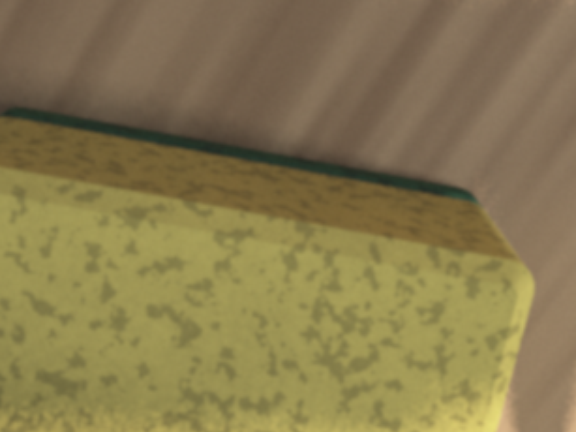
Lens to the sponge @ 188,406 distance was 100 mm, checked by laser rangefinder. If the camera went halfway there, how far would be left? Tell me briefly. That comes to 50 mm.
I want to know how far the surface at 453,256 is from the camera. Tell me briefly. 98 mm.
